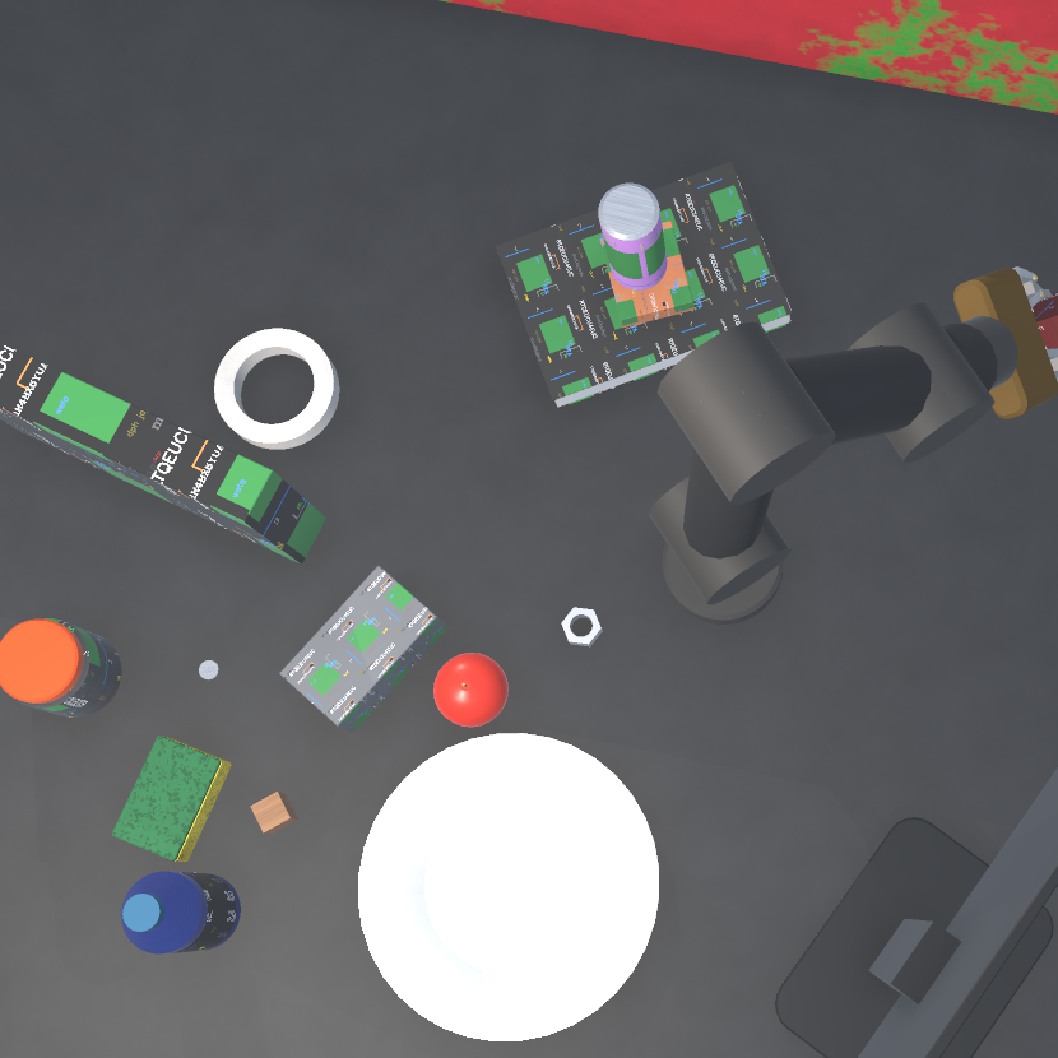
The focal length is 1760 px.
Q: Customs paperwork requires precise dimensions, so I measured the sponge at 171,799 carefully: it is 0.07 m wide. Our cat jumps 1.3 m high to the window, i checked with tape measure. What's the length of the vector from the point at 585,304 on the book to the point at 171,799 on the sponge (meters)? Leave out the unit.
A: 0.59
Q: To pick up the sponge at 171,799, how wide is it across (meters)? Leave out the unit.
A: 0.07
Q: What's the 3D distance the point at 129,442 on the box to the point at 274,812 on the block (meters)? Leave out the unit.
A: 0.36
